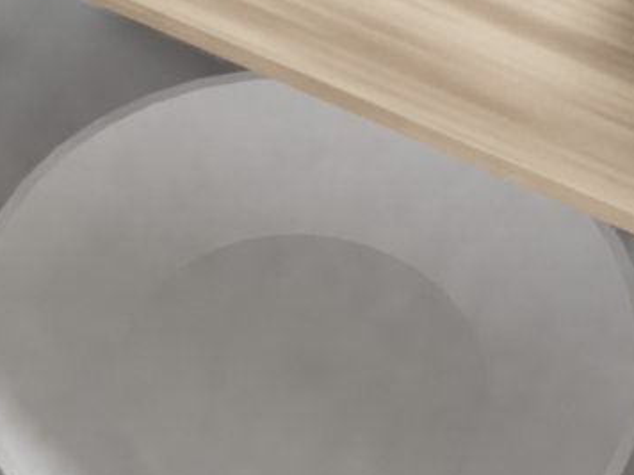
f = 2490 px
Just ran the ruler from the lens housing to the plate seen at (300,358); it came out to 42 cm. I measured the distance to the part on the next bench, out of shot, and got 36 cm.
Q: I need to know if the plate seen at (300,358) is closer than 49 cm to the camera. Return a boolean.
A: True
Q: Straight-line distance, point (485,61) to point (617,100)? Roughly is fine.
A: Around 2 cm
